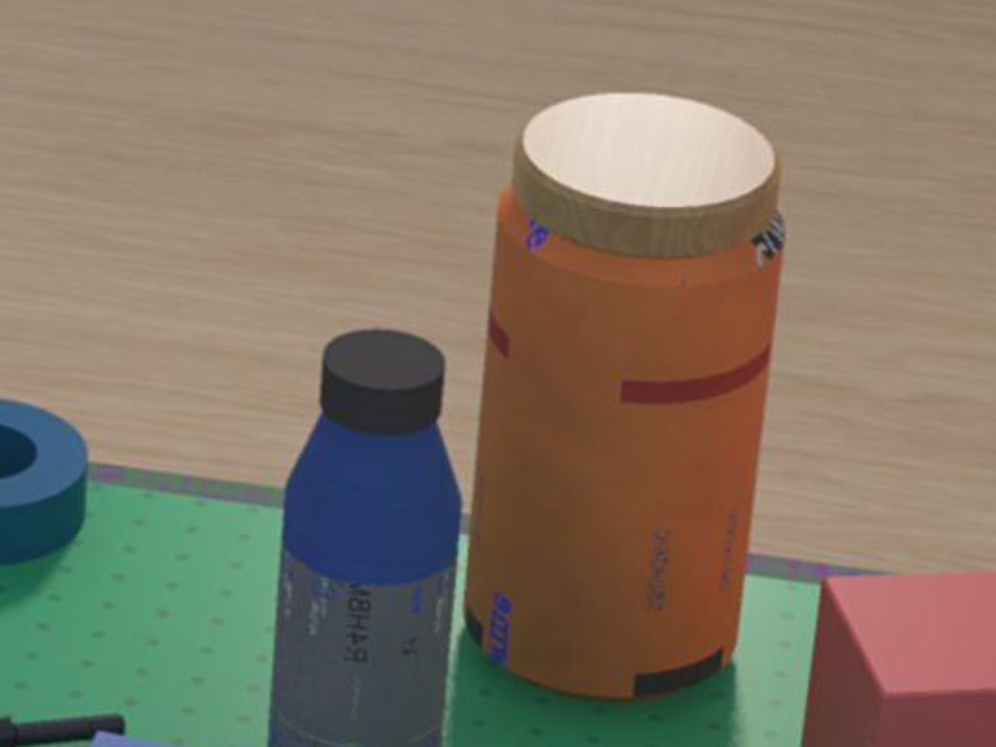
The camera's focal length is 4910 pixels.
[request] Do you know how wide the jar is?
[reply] 0.07 m
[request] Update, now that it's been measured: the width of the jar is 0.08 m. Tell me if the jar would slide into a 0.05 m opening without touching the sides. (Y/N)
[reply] N
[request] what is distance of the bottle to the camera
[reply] 1.35 m
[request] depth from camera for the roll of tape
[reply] 1.51 m
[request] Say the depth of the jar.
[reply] 1.39 m
